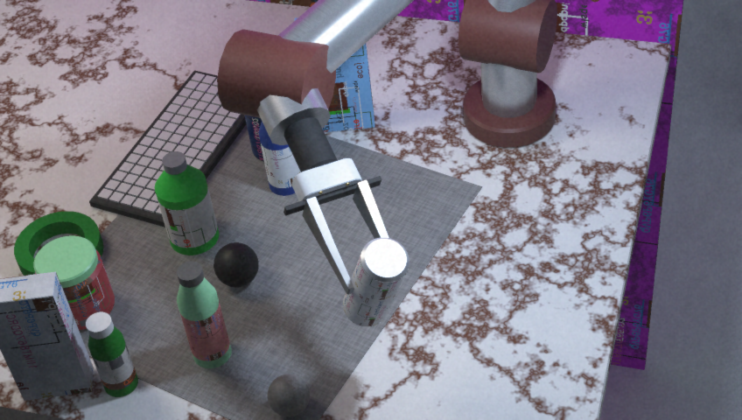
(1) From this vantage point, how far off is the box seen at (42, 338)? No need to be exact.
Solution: About 5 feet
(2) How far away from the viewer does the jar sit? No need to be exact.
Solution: About 5 feet
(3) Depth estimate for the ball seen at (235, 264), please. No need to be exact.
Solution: About 5 feet
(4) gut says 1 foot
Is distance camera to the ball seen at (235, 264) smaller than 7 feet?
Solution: Yes
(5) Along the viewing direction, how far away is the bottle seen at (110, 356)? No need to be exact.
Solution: About 5 feet
